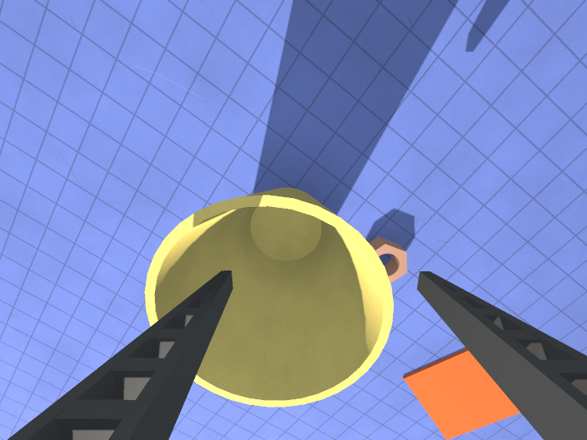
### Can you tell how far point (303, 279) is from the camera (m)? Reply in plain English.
Seen from the camera, point (303, 279) lies at a depth of 0.137 m.

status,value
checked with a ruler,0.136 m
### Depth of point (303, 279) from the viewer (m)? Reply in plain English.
Point (303, 279) is at a depth of 0.136 m.

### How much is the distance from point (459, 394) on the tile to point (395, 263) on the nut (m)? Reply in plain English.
A straight line from point (459, 394) on the tile to point (395, 263) on the nut would be 0.139 m long.

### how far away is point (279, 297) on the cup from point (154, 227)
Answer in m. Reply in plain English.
The 3D distance between point (279, 297) on the cup and point (154, 227) comes to 0.101 m.

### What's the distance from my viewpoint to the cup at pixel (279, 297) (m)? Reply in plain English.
The cup at pixel (279, 297) is at a depth of 0.126 m.

